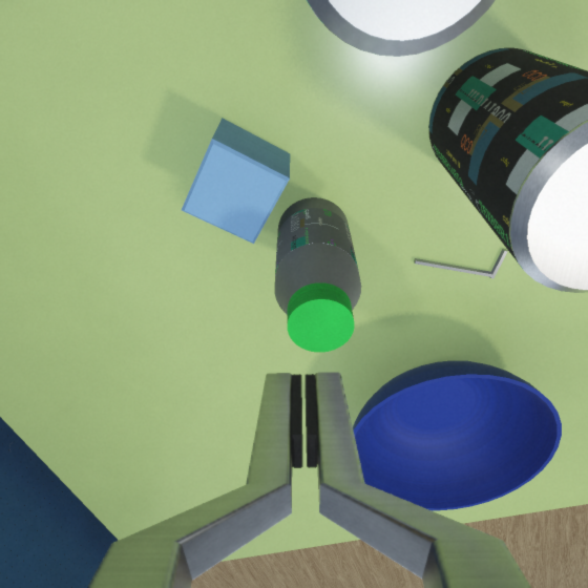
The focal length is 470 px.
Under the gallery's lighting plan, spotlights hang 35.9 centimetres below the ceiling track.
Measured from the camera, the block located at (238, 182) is 22.8 centimetres away.
